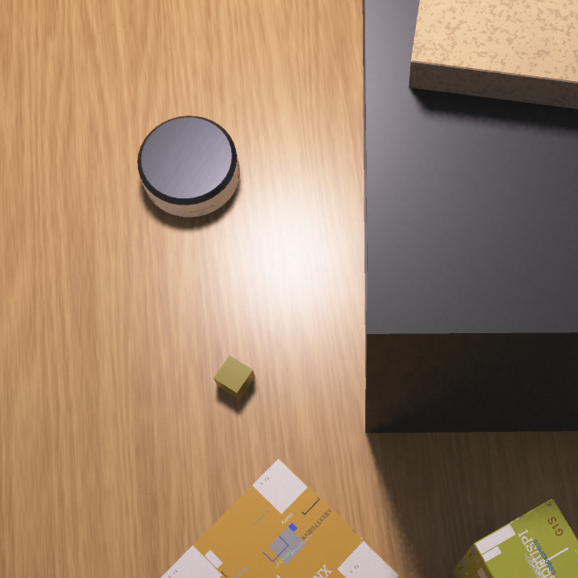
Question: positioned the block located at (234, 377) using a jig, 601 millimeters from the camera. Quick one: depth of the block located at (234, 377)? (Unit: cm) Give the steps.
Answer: Depth ≈ 60.1 cm (as stated)
Answer: 60.1 cm
